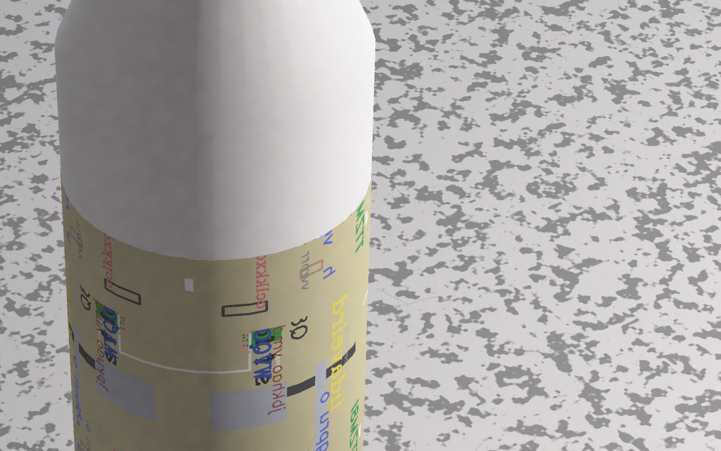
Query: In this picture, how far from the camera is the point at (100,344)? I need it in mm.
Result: Its depth is about 666 mm.
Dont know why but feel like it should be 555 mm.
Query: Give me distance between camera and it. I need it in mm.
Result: Its depth is about 666 mm.
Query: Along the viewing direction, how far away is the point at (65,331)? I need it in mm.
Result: The depth is 854 mm.
